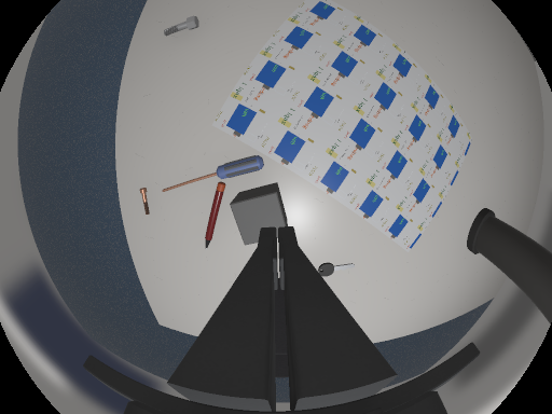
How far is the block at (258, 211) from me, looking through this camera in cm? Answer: 15.4 centimeters or so.
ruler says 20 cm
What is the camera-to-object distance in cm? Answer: That's given as 20 centimeters.
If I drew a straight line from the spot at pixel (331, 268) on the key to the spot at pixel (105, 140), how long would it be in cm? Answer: Straight line: 184.7 centimeters.
